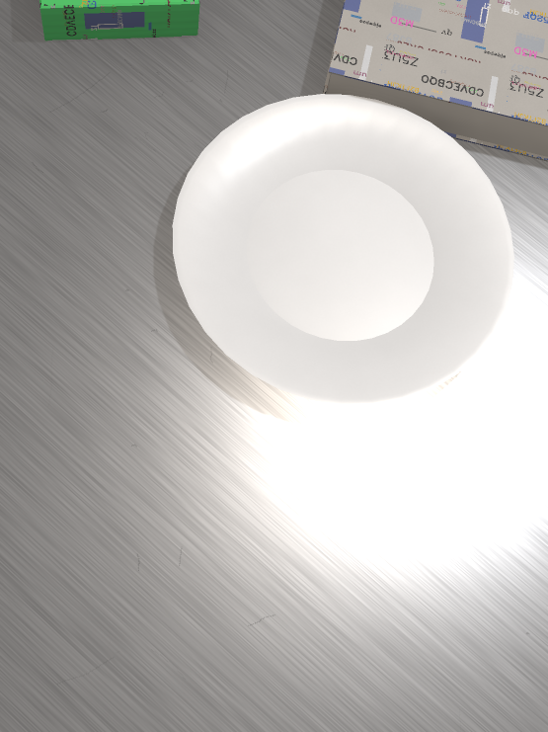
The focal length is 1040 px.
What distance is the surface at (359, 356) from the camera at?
The depth is 18.2 in.

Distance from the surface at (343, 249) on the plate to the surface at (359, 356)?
The distance is about 2.2 in.

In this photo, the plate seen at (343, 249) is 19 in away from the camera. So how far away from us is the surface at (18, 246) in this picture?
18.5 in.

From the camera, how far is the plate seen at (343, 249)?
Depth: 19 in.

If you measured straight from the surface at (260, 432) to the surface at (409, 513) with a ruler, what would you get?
It comes to 2.9 in.

